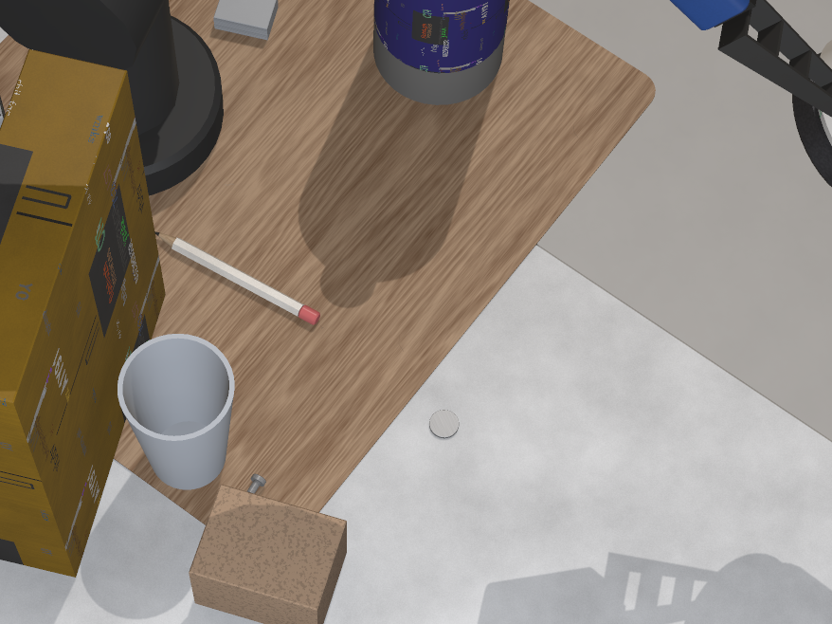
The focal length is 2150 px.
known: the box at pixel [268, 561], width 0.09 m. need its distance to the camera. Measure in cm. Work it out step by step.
Physical size ≈ 9.0 cm, as given
Edge pixels: (200, 541), (336, 581)
Apparent size = sqrt((336 - 200)^2 + (581 - 541)^2) = 142 px
Distance = focal length * physical size / apparent size = 2150 * 9.0 / 142 = 136.3 cm
